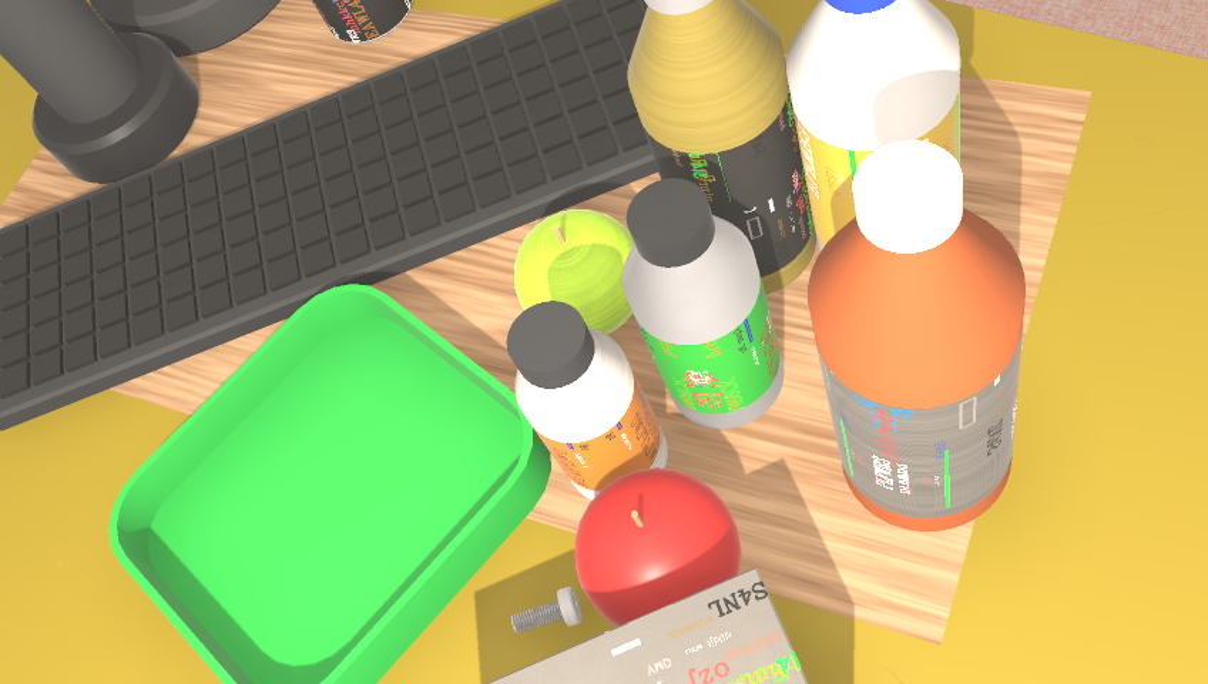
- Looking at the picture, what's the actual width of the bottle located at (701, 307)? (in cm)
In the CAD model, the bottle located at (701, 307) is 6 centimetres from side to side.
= 6
